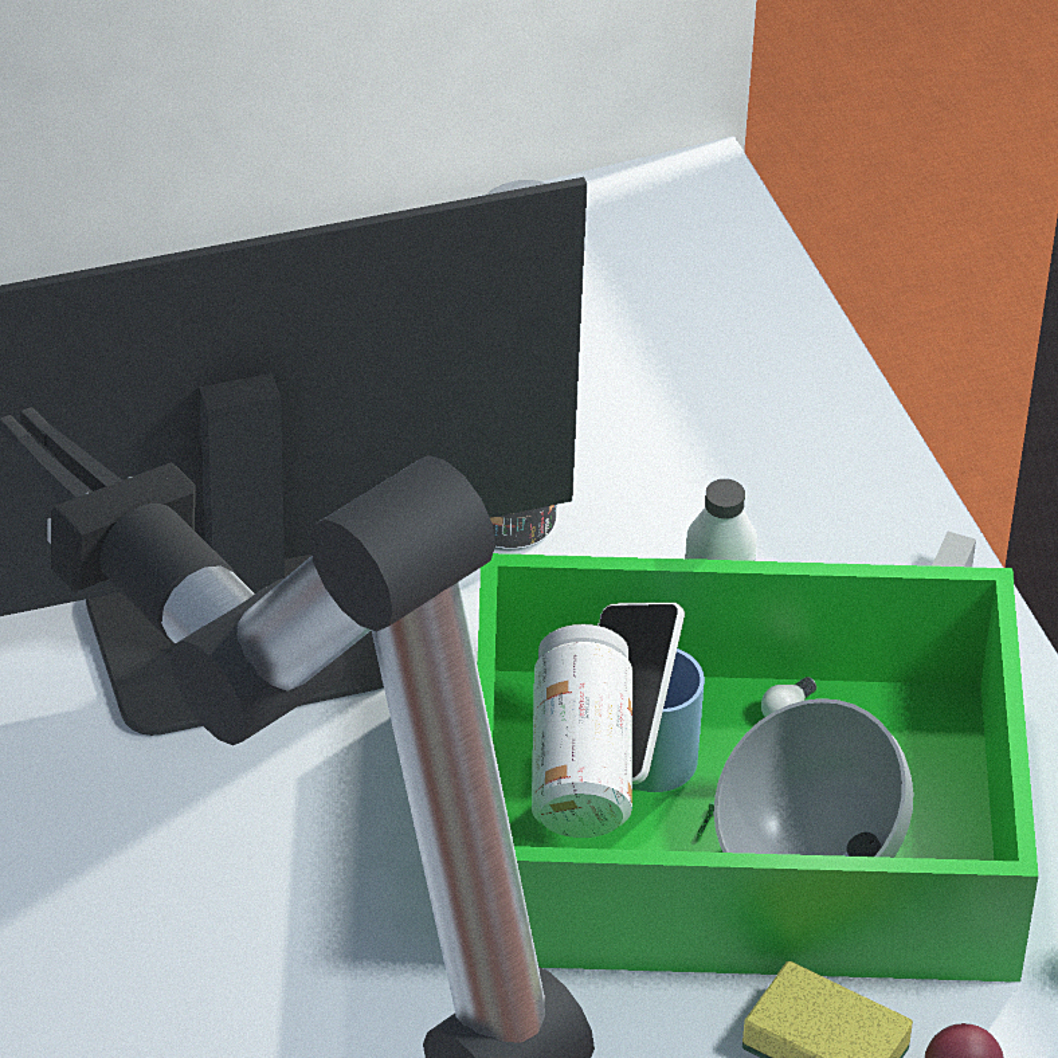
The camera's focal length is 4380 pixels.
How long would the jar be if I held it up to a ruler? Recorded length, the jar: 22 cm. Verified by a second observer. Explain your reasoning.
Physical span ≈ 22.0 cm (as stated)
Answer: 22.0 cm
